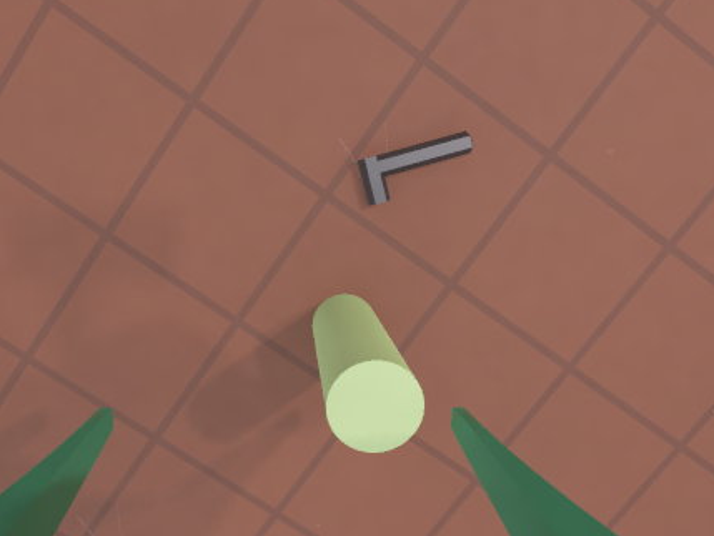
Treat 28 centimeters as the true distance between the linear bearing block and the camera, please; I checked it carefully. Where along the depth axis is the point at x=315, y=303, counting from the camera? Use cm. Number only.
19.3
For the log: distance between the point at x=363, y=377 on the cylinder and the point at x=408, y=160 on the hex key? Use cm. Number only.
8.6
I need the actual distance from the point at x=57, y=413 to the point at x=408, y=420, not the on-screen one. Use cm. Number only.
14.4
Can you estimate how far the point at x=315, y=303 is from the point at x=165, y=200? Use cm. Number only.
6.8
